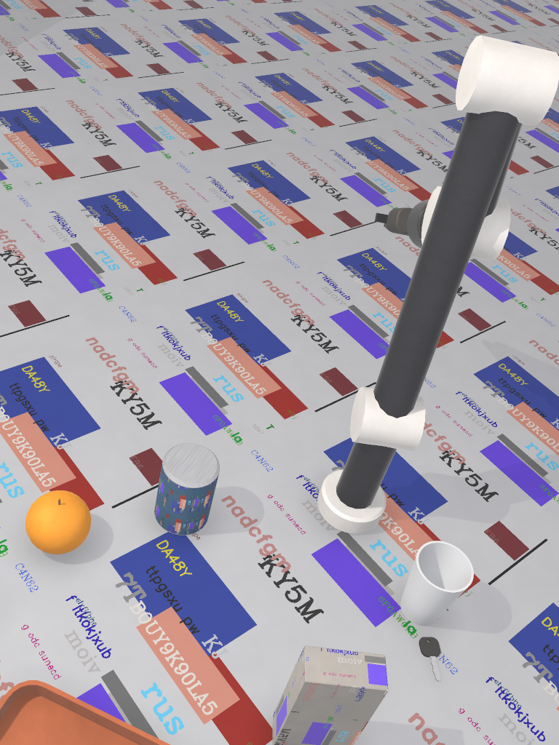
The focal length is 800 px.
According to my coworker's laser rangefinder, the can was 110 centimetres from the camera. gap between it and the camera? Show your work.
Distance from the camera ≈ 110.0 cm, as given
There's nothing to calculate: the depth is 110.0 cm.
